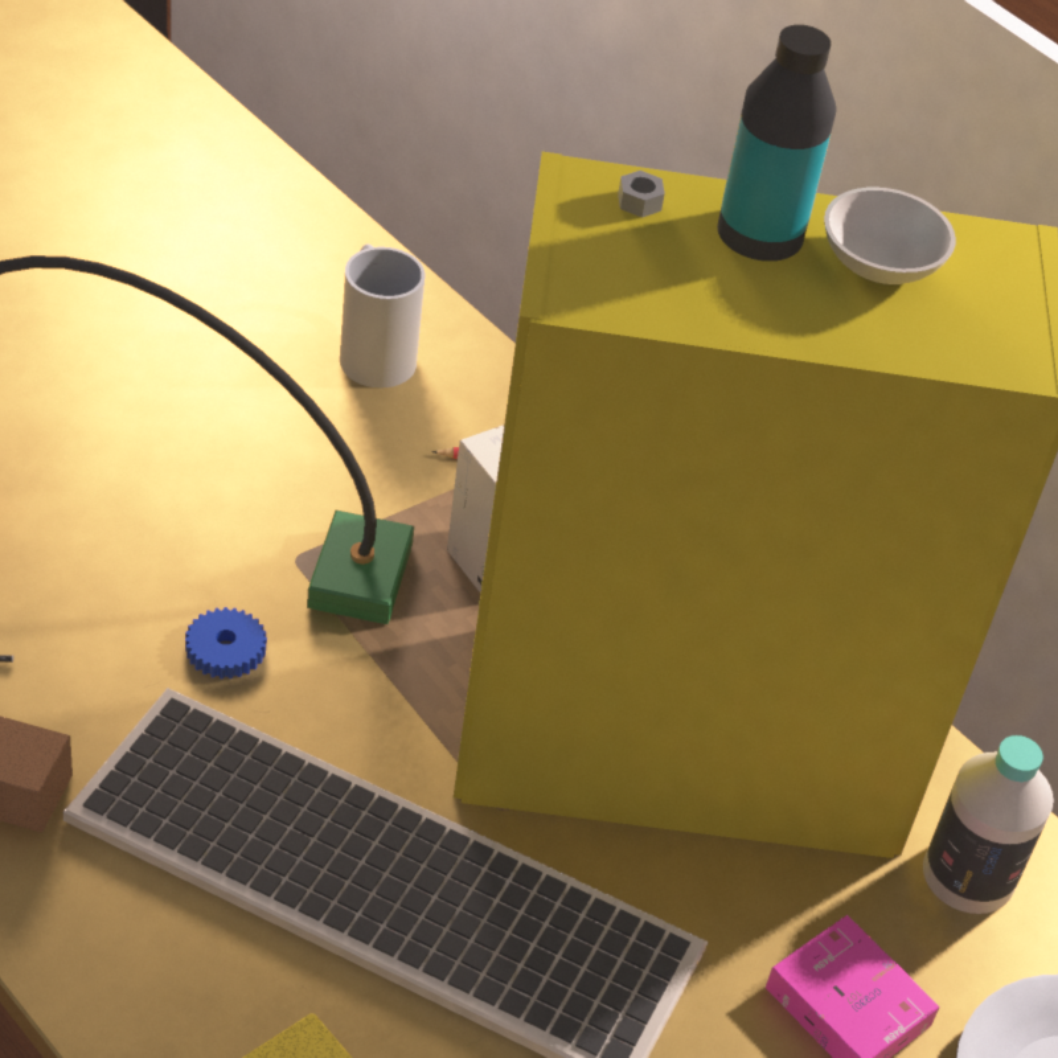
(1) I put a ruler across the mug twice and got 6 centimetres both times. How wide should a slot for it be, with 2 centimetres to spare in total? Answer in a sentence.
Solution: Going by the figure you gave, it's 8 centimetres.
